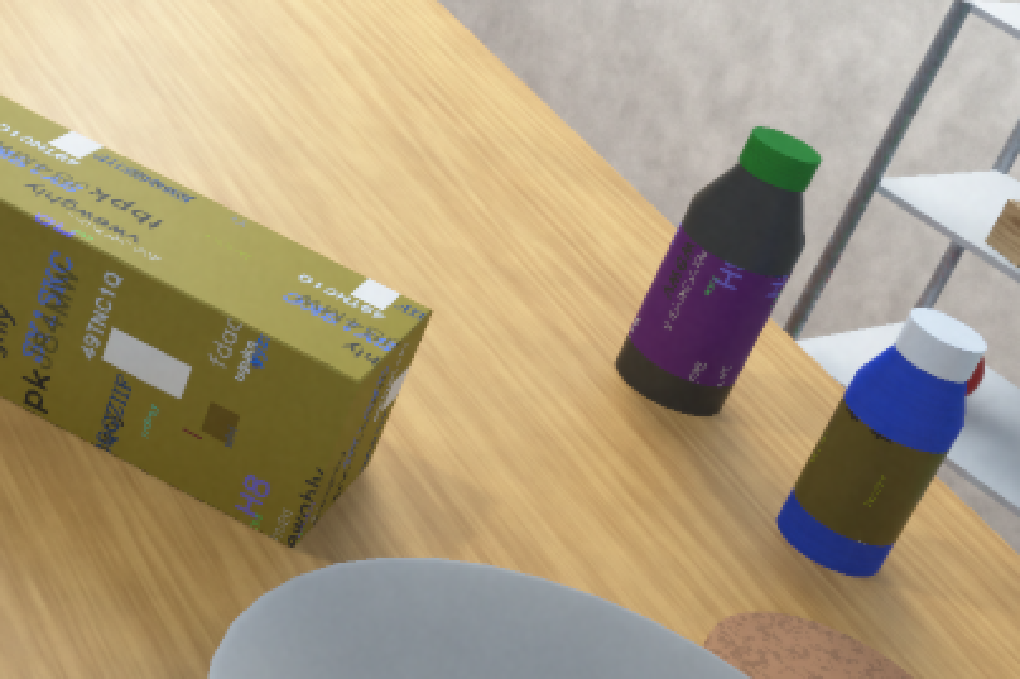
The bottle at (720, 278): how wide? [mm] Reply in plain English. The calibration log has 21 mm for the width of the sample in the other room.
Measured across, the bottle at (720, 278) comes to 48 mm.
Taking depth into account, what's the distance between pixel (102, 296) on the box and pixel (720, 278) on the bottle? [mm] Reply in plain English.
Measured point to point, pixel (102, 296) on the box and pixel (720, 278) on the bottle are 286 mm apart.
